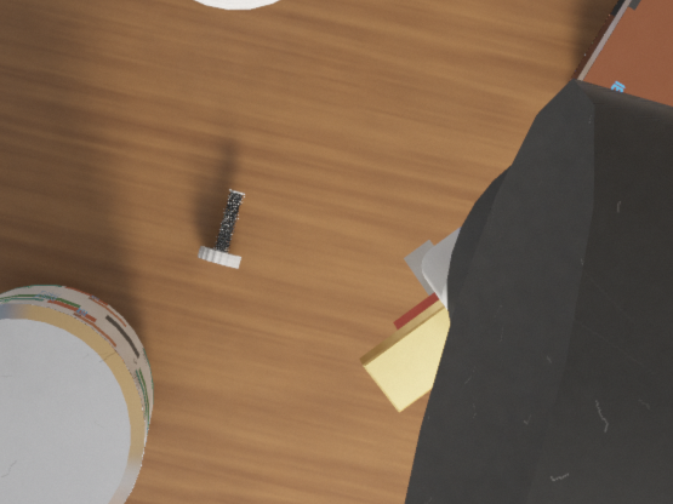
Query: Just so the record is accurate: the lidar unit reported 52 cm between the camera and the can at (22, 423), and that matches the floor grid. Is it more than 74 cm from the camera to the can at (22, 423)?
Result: No
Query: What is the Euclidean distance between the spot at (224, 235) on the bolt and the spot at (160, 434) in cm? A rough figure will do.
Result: 7
